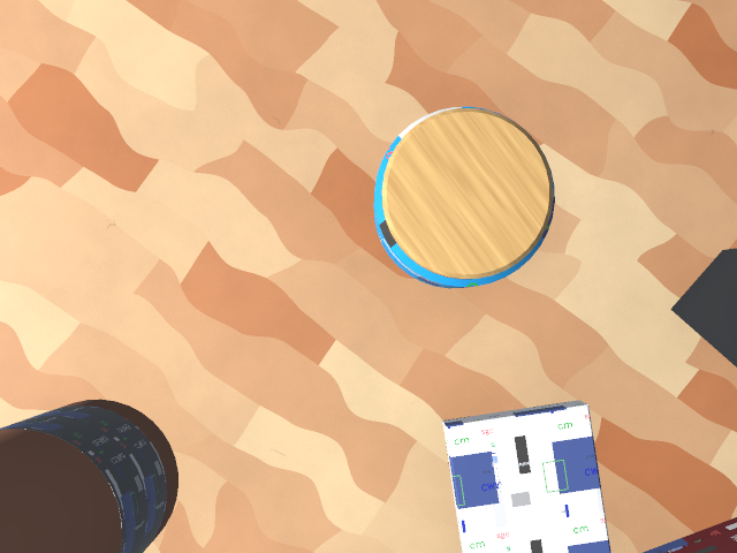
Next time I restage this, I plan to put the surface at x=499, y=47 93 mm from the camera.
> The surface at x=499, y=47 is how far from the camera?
Approx. 681 mm.
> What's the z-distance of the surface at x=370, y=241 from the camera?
Approx. 680 mm.
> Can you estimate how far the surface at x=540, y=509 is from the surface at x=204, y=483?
Approx. 180 mm.
